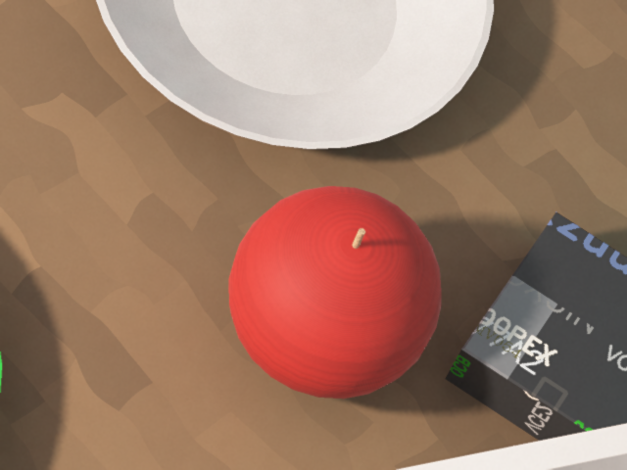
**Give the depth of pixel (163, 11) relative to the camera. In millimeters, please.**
990

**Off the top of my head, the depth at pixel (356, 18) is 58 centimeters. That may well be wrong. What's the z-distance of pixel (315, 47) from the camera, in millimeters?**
999

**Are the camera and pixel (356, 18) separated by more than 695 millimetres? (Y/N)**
Y.

